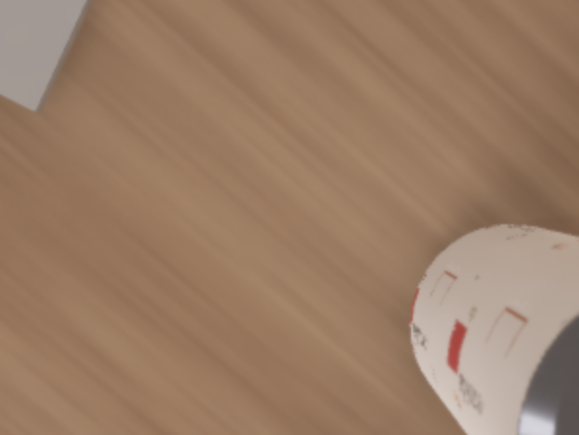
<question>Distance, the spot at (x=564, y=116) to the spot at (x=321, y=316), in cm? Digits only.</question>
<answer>8.4</answer>
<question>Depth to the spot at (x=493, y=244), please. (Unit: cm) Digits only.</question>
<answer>25.1</answer>
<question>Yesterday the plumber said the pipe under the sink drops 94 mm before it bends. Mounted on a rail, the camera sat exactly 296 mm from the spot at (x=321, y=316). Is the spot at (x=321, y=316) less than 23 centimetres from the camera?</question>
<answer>No</answer>
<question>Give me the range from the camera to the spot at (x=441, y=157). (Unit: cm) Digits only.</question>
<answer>29.5</answer>
